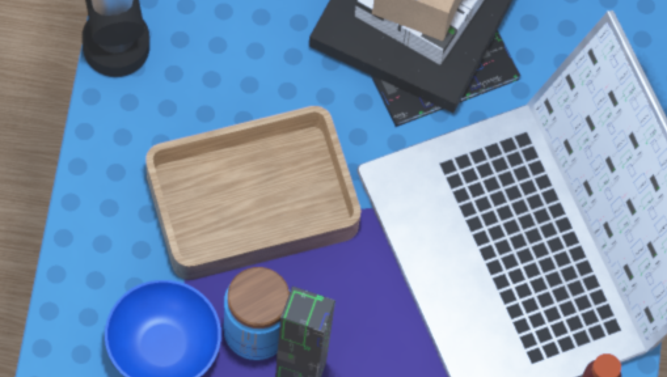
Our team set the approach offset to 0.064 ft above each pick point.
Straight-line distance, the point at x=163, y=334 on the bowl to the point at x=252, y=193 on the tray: 0.7 ft.
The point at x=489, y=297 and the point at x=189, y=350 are 1.1 ft apart.
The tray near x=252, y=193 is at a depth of 9.8 ft.
